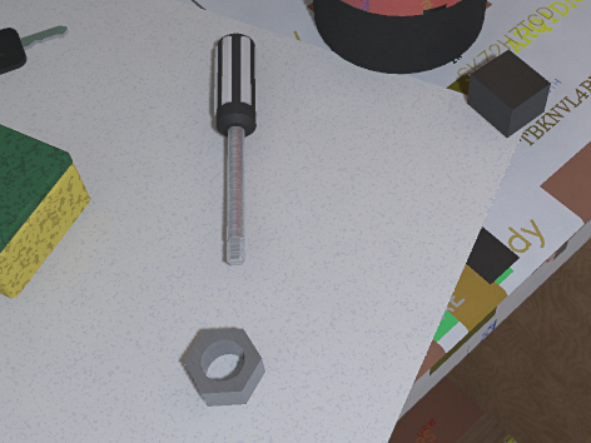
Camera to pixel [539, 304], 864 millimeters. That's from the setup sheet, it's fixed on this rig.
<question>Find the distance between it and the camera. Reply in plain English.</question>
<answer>Pixel [539, 304] is at a depth of 864 millimeters.</answer>
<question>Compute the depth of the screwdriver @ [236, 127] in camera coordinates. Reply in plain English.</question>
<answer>The screwdriver @ [236, 127] has a depth from the camera of 411 millimeters.</answer>
